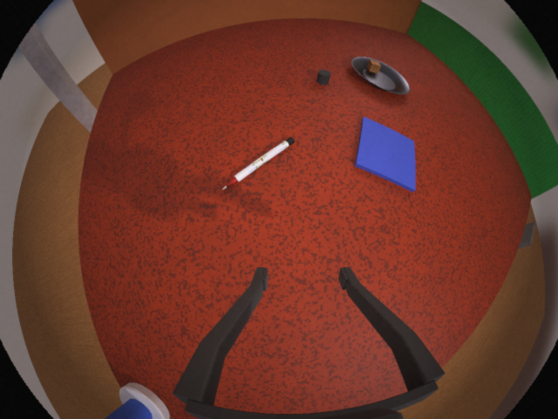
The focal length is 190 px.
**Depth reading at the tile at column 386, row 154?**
Maybe 27 centimetres.

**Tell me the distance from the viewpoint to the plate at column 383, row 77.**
It's roughly 35 centimetres from the lens.

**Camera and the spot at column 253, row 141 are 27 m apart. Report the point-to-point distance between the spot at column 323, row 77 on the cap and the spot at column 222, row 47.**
32 centimetres or so.

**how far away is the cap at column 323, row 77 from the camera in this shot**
That's 30 centimetres.

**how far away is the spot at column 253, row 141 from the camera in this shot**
27 m can't be right. It looks like about 27 centimetres.

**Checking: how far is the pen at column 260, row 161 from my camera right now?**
Roughly 25 centimetres from the viewpoint.

